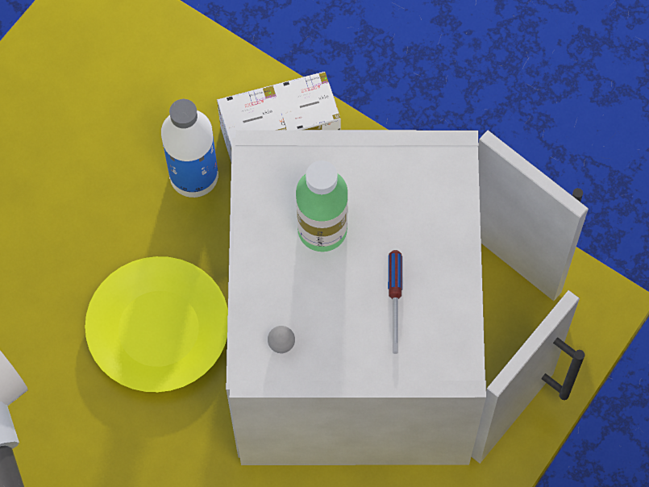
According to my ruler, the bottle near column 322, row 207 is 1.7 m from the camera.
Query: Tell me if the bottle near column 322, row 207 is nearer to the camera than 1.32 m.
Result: No.
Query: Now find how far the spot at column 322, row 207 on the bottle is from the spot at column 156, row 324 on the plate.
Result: 0.38 m.
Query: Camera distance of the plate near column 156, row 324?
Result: 2.01 m.
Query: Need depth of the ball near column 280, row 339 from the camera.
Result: 1.73 m.
